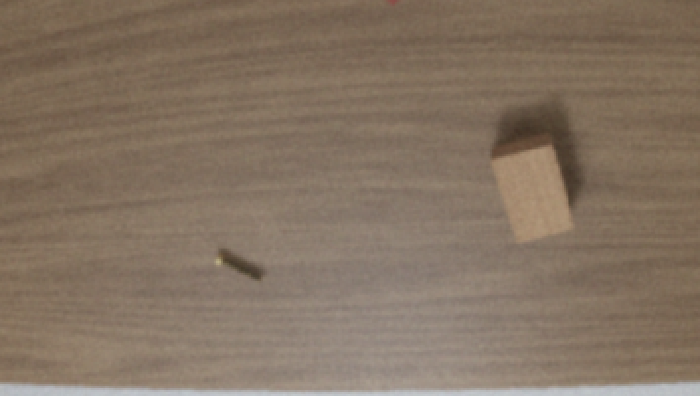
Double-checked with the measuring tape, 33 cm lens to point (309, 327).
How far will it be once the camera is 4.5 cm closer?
28.5 cm.

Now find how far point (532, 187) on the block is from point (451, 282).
Approximately 6.5 cm.

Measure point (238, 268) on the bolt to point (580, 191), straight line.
Approximately 15.9 cm.

